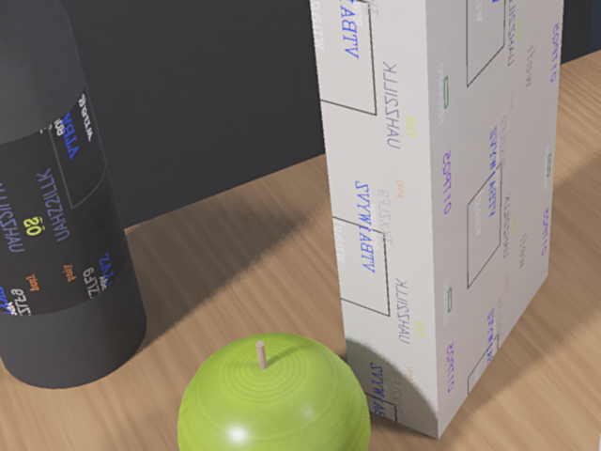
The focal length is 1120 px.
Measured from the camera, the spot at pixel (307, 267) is 47 centimeters away.
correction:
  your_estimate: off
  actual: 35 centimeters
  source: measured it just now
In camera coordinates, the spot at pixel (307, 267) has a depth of 35 centimeters.
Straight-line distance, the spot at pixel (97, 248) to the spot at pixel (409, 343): 9 centimeters.
